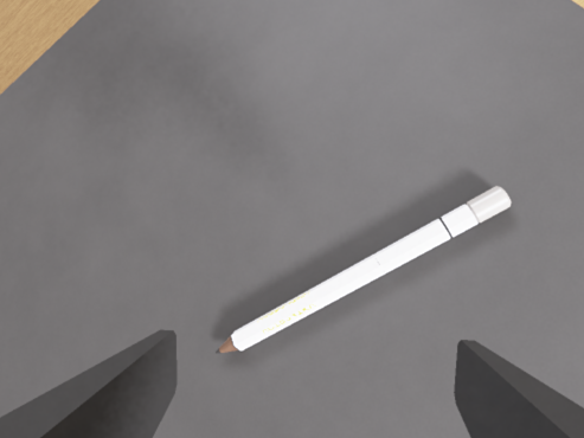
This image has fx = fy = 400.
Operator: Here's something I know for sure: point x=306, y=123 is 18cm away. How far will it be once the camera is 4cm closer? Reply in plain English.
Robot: That would be 14cm.
